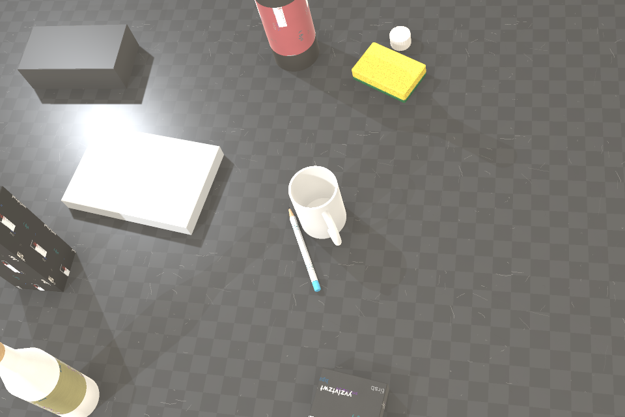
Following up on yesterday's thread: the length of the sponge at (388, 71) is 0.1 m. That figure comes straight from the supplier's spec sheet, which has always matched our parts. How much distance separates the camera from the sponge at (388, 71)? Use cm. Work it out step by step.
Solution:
Physical size ≈ 10.0 cm (your figure)
Edges: (360, 58), (417, 85)
Apparent size = √((417 − 360)² + (85 − 58)²) = 63 px
Focal length ≈ 730 px
Depth = focal length × physical size / apparent size = 730 × 10.0 / 63 = 115.9 cm
